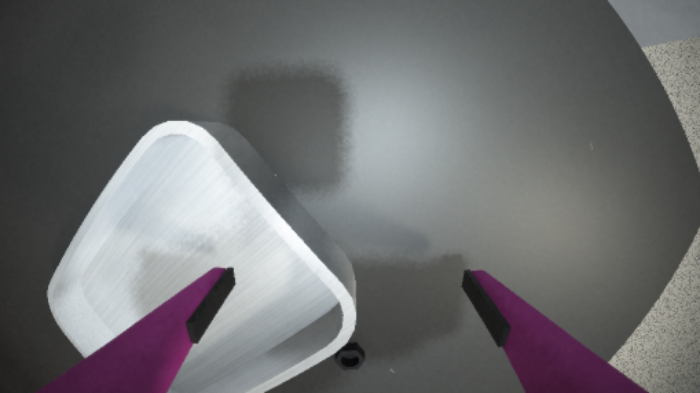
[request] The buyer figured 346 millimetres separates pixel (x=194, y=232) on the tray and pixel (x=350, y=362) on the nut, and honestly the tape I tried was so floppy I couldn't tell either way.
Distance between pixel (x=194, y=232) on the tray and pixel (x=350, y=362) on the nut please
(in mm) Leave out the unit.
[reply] 97
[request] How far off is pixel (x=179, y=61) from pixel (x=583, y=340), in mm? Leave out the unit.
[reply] 274
